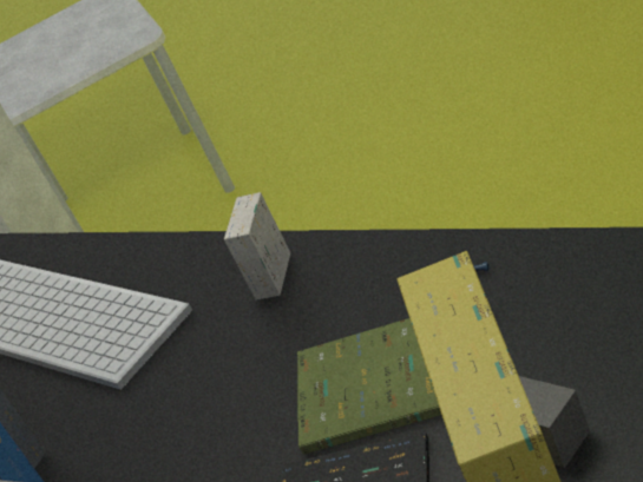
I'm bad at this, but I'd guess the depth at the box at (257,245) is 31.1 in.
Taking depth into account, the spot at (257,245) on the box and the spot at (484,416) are 27 in apart.
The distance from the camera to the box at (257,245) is 61 in.
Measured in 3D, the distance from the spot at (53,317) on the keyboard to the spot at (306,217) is 67 in.
